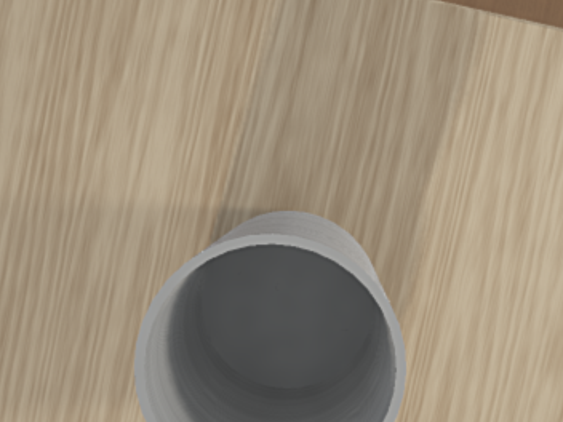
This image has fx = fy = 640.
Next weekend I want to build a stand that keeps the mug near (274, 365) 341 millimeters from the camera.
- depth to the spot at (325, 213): 283 millimeters
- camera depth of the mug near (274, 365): 285 millimeters
